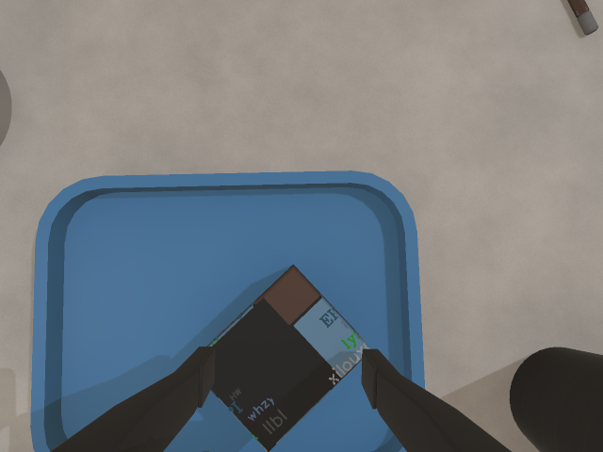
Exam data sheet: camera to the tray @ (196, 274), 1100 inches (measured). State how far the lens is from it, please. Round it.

I think there's been a mix-up: it looks like 8 inches, not 1100 inches.

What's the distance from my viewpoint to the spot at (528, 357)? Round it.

8 inches

